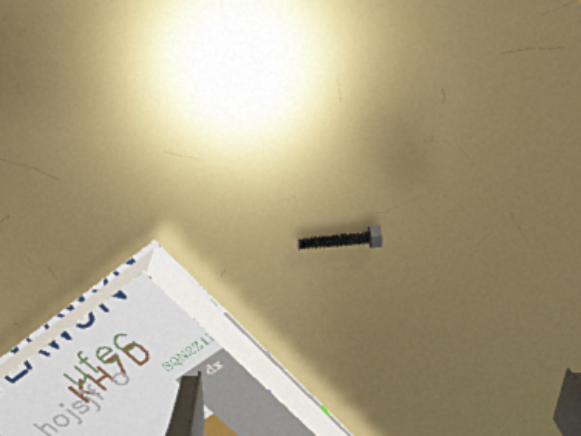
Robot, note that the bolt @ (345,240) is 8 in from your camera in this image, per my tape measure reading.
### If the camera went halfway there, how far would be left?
4 in

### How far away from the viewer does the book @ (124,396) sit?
8.1 in

